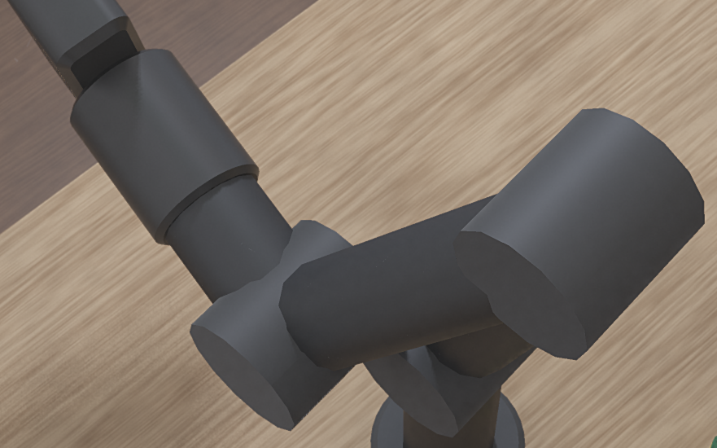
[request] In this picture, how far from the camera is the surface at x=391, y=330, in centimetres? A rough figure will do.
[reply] 74 centimetres
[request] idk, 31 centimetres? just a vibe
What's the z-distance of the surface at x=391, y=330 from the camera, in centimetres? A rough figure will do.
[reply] 74 centimetres
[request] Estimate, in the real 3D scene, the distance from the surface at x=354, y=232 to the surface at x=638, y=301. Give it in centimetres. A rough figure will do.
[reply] 18 centimetres
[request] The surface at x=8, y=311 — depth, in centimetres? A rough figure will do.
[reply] 108 centimetres
